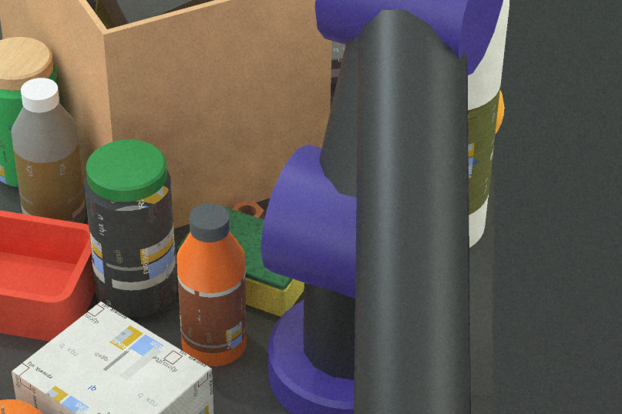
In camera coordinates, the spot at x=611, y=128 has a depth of 2.7 m.
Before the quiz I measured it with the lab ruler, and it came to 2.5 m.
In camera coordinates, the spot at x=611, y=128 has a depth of 2.5 m.
